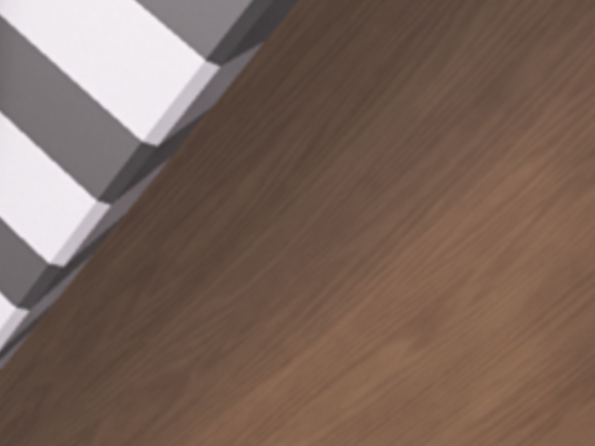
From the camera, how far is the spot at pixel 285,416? 111.2 centimeters
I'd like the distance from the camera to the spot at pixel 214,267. 103.7 centimeters
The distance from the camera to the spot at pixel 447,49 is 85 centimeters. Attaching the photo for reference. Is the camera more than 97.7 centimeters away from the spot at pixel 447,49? No
